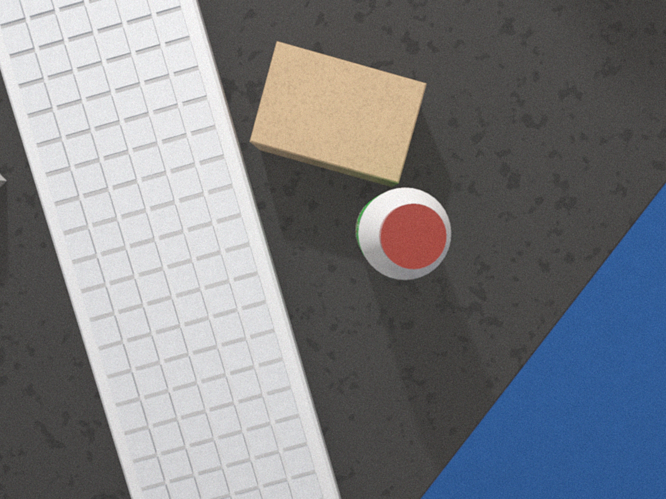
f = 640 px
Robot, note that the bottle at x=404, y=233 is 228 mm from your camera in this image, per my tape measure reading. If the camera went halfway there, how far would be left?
114 mm
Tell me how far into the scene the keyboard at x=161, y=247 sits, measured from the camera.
319 mm
